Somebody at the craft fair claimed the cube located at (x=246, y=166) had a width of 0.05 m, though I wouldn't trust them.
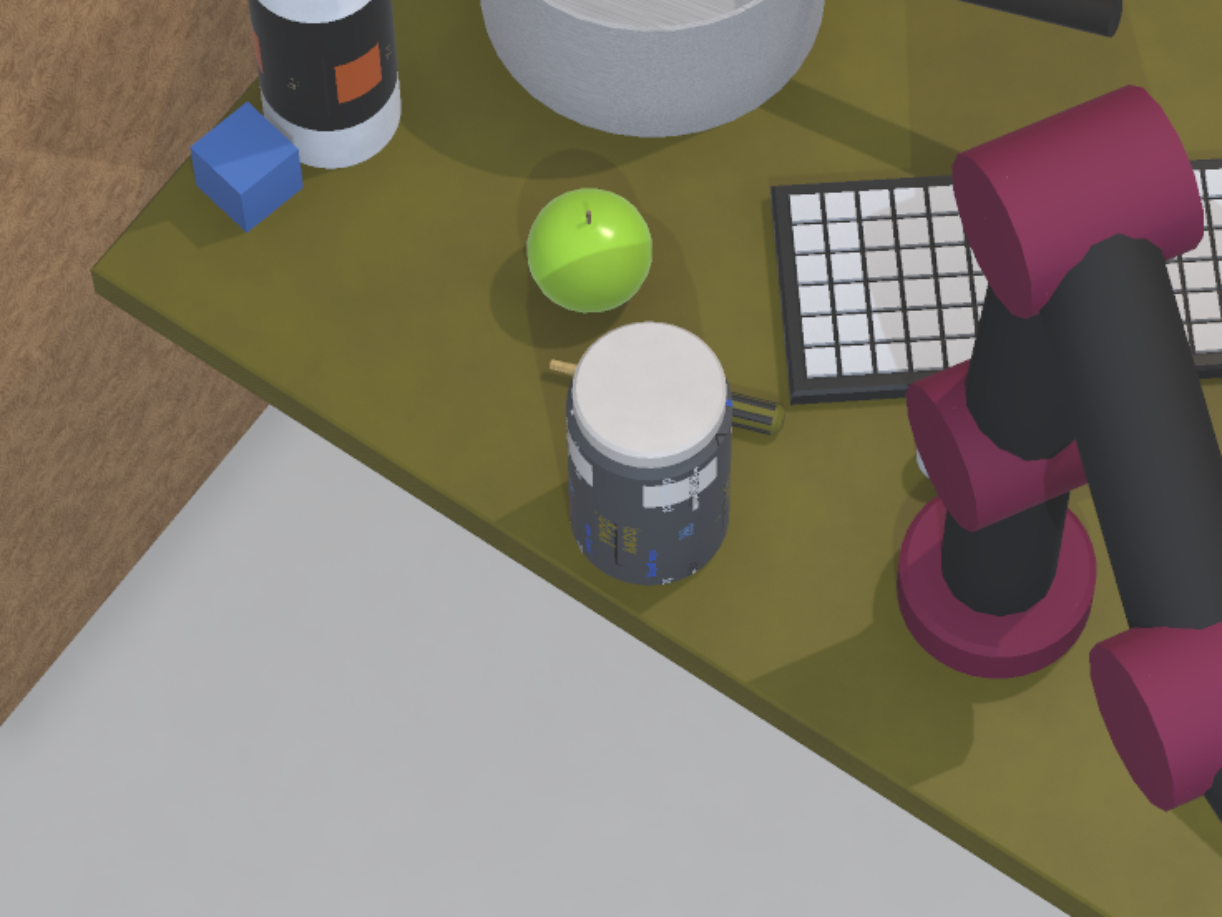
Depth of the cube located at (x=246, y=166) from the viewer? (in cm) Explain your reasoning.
Physical span ≈ 5.3 cm
Edges: (210, 196), (283, 137)
Apparent span = sqrt((283 - 210)^2 + (196 - 137)^2) = 94 px
Focal length ≈ 4790 px
Depth = focal length * physical span / apparent span = 4790 * 5.3 / 94 = 270.1 cm
